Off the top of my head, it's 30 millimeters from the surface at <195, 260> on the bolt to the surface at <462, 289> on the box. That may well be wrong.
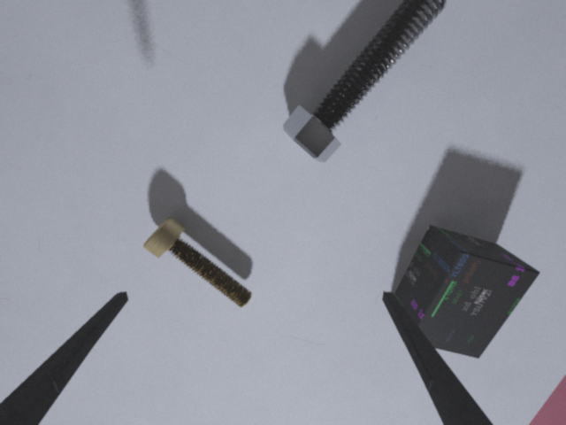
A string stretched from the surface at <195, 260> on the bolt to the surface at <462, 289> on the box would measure 148 millimeters.
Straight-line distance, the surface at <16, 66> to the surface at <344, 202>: 186 millimeters.
